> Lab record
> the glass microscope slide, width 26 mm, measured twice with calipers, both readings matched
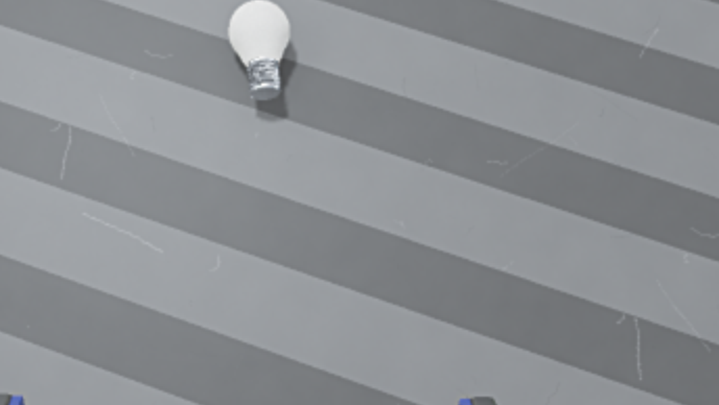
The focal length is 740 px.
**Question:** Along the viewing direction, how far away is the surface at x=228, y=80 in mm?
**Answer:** 283 mm

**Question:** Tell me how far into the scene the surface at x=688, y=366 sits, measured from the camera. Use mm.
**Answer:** 274 mm

